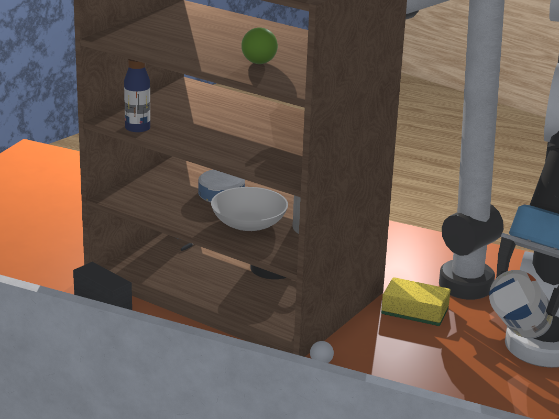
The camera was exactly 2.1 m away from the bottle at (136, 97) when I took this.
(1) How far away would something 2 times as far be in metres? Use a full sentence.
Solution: That would be 4.2 m.
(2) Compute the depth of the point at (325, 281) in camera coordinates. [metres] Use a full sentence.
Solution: The camera sees the point at (325, 281) at a depth of 2.08 m.
